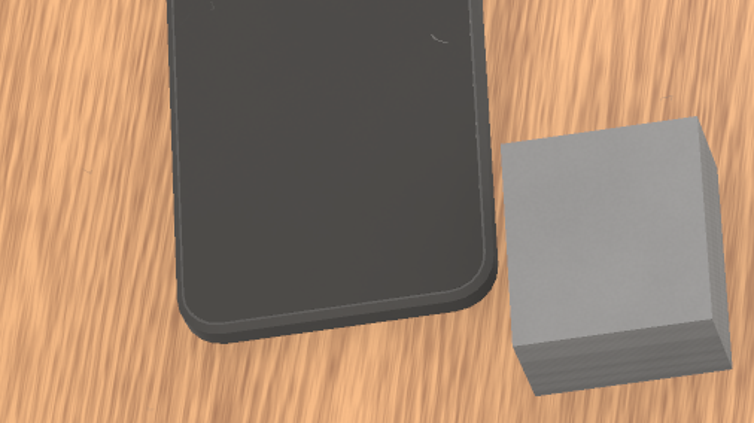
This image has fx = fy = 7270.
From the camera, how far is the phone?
5 ft

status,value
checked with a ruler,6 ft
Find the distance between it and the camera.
6 ft

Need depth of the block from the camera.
6 ft

